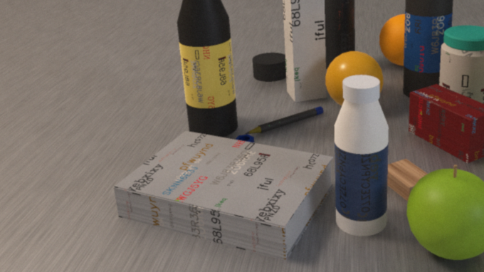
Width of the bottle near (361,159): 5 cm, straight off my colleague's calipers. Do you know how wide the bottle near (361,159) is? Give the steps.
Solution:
Physical size = 5.0 cm (as stated)
There's nothing to calculate: the width is 5.0 cm.
